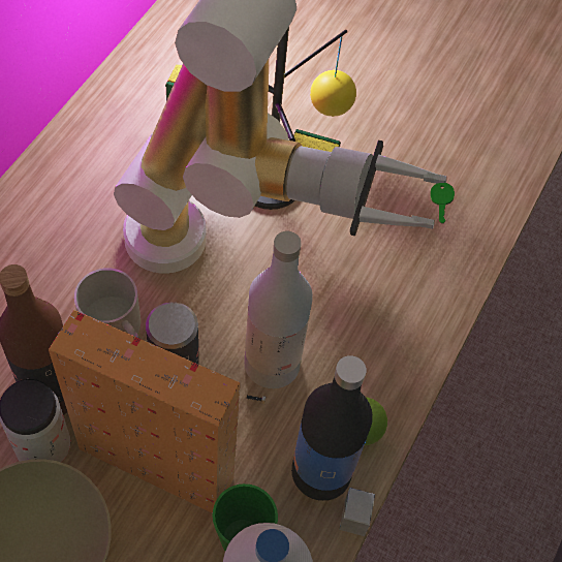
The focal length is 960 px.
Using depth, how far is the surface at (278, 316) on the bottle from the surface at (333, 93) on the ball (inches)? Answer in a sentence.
As the crow flies, the surface at (278, 316) on the bottle to the surface at (333, 93) on the ball is 15.6 inches.
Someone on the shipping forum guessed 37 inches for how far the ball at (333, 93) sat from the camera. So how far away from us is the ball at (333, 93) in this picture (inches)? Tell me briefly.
The depth at the ball at (333, 93) is 53.7 inches.
